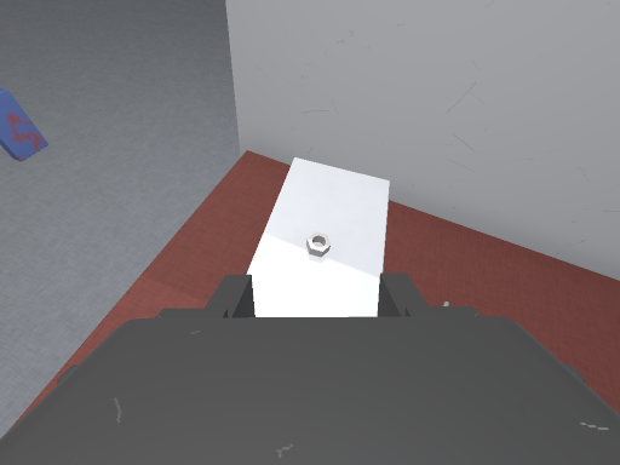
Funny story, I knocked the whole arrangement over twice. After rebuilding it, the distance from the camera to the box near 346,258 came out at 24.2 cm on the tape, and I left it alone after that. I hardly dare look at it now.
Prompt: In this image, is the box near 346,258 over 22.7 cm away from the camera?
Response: Yes.

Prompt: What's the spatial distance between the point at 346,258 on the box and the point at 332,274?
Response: 2.1 cm.

